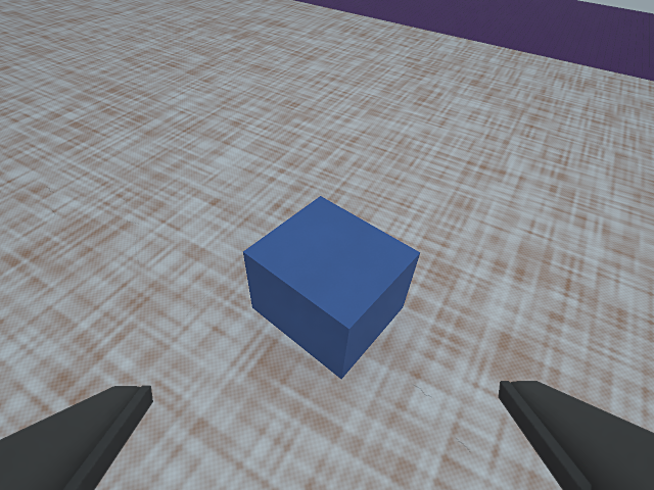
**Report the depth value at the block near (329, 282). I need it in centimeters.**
17.9 cm.

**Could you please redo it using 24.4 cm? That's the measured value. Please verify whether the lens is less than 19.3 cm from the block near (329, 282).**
No.

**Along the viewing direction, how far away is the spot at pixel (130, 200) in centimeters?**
38.6 cm.

